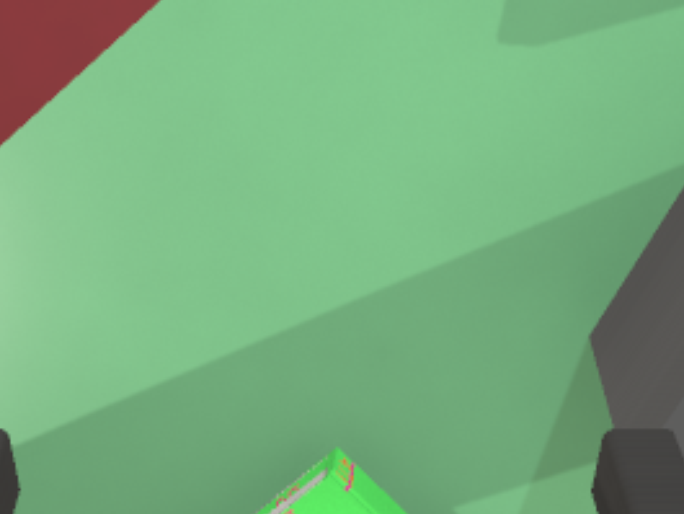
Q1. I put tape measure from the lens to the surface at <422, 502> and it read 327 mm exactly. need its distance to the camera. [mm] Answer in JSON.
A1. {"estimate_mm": 327}

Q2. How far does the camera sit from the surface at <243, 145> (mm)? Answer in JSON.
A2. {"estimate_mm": 295}

